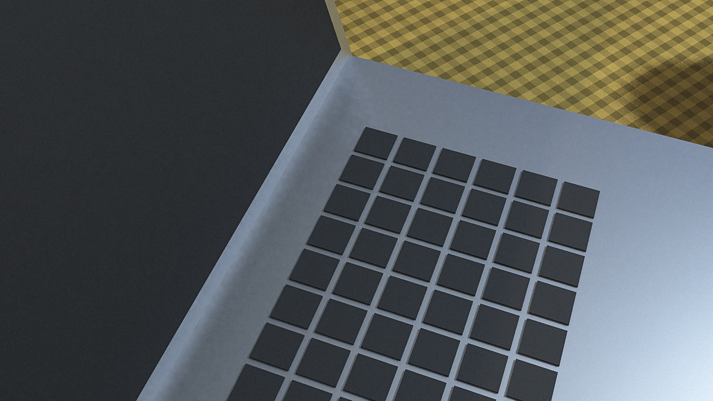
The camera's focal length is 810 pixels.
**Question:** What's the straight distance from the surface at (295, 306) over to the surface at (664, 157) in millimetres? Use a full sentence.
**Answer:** The vector from the surface at (295, 306) to the surface at (664, 157) has a length of 186 mm.

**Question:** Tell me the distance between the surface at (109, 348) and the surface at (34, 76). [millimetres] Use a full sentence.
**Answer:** The straight-line distance between the surface at (109, 348) and the surface at (34, 76) is 94 mm.

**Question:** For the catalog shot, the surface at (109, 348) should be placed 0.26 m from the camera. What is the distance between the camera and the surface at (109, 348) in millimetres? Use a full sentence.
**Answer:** The range from the camera to the surface at (109, 348) is 273 mm.

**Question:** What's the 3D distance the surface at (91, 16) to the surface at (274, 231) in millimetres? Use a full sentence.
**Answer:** From the surface at (91, 16) to the surface at (274, 231) it is 126 mm.

